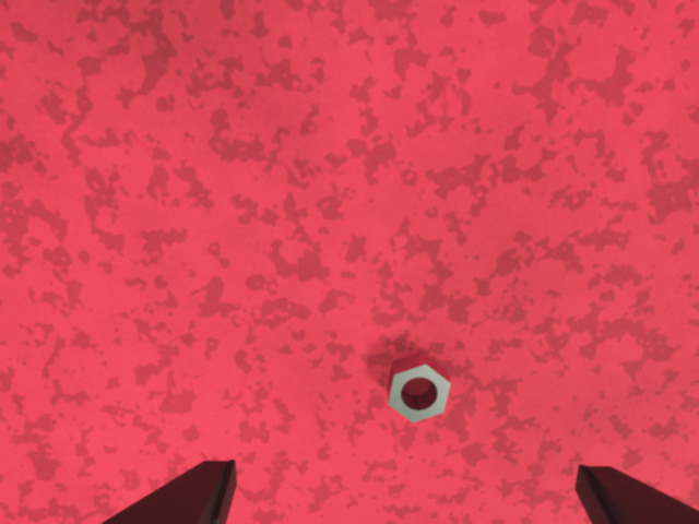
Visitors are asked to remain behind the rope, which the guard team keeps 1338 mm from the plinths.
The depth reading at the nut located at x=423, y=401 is 175 mm.
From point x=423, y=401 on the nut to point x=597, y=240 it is 66 mm.
